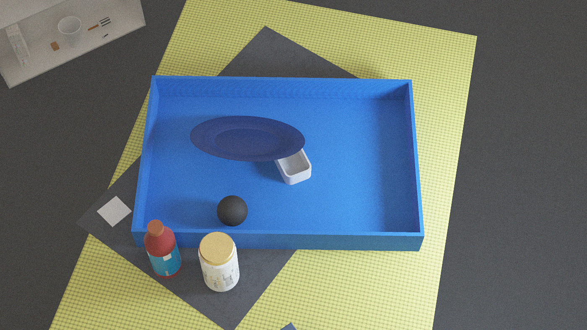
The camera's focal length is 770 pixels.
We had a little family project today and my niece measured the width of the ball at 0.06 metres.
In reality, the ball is 0.06 metres wide.
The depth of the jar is 1.37 metres.
